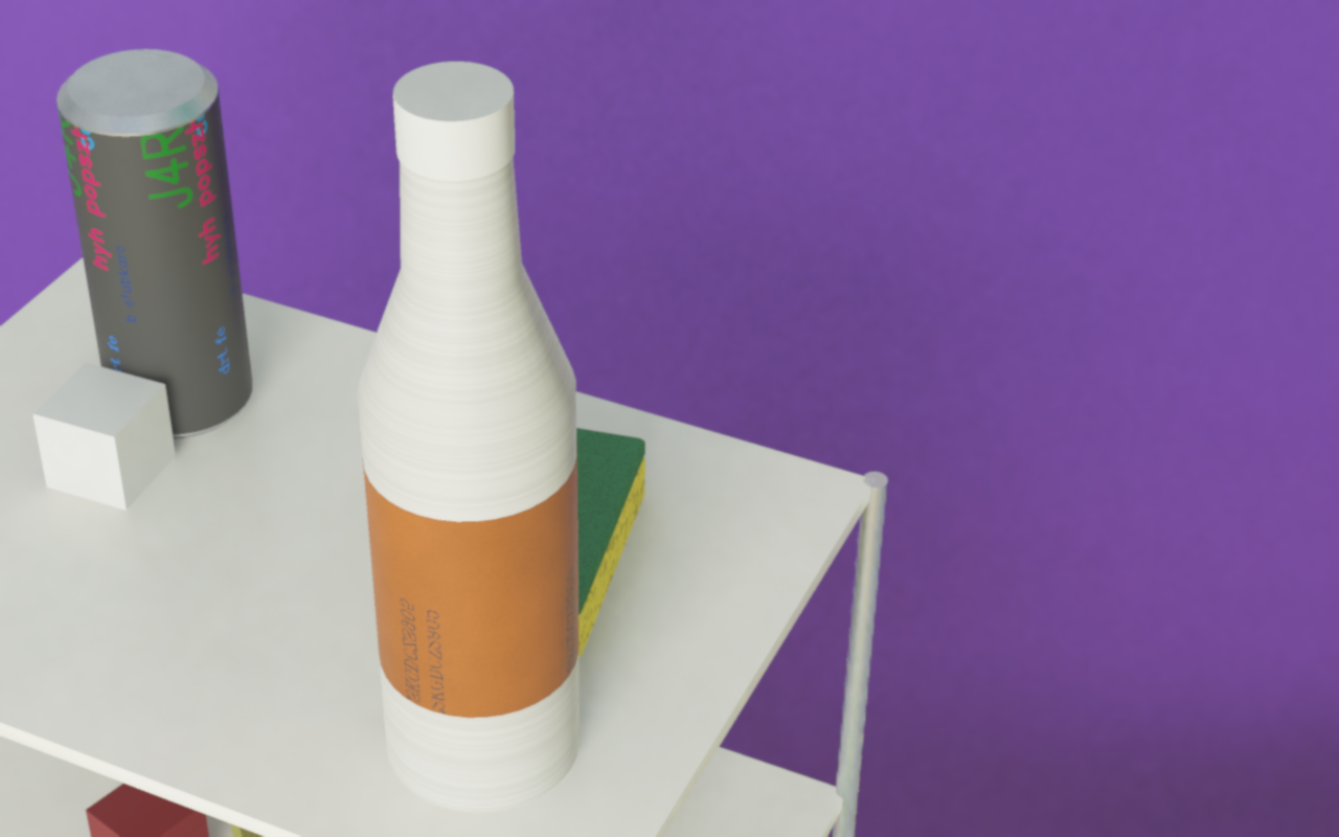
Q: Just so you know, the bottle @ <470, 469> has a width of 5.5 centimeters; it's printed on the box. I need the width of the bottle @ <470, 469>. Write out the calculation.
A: True size = 5.5 cm (your figure)
No estimate is needed, so the answer is 5.5 cm.
